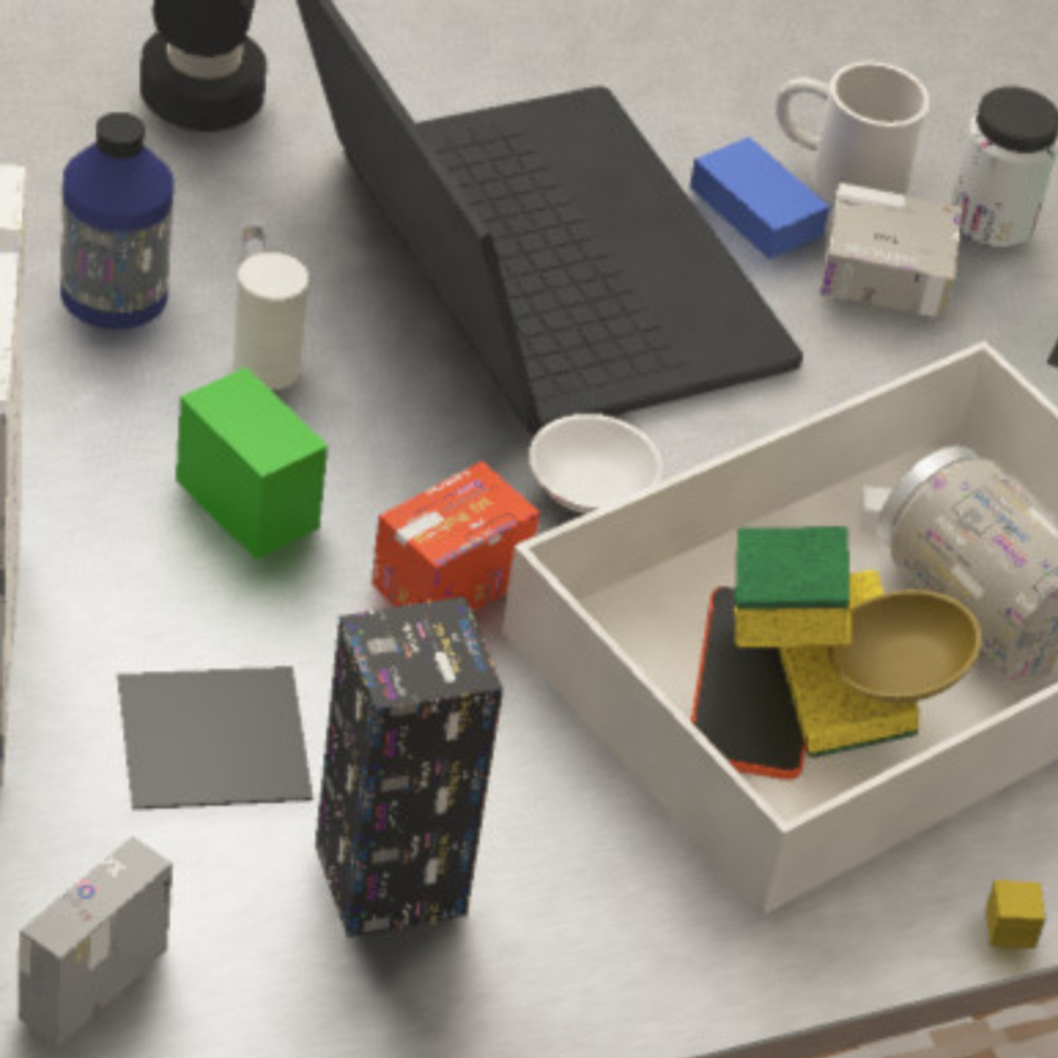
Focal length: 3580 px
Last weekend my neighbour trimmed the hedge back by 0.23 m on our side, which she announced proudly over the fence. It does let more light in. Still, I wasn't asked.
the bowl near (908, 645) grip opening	0.08 m
